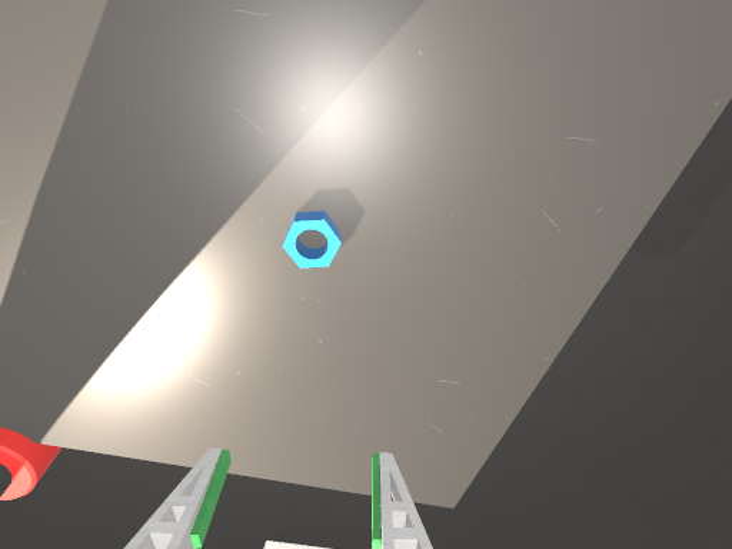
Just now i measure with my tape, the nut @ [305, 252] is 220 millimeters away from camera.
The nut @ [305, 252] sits 220 millimeters from the camera.
